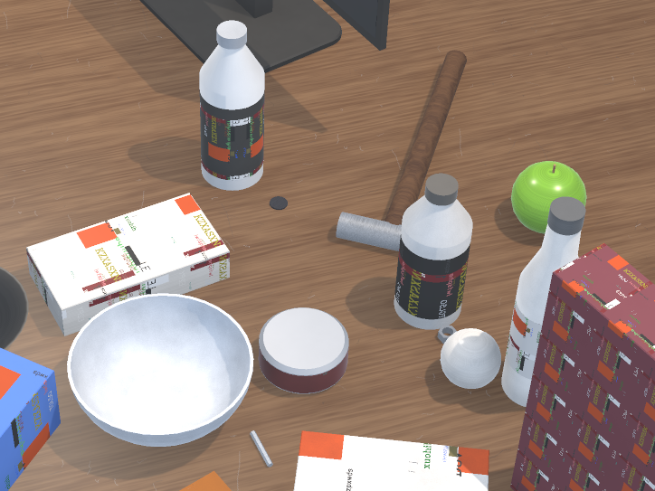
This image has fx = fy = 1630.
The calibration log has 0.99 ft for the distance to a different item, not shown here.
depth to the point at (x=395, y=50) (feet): 6.2
